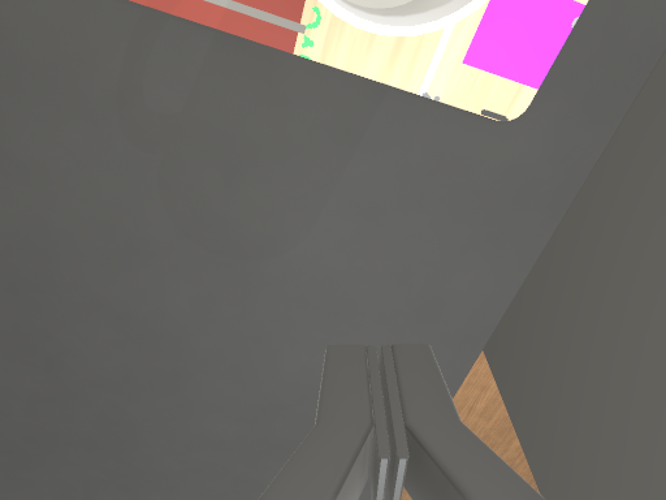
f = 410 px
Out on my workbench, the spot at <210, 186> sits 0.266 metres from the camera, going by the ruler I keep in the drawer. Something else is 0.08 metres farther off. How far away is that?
0.346 metres

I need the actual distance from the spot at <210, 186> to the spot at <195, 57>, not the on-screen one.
0.077 metres

